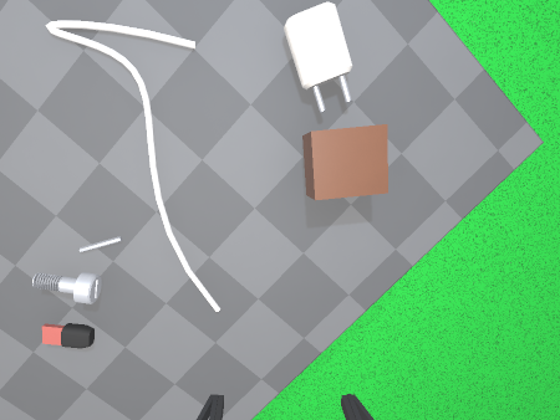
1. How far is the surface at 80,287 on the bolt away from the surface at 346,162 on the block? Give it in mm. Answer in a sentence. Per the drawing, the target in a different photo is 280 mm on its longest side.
It comes to 207 mm.
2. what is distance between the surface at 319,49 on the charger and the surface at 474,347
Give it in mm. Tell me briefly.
roughly 1103 mm
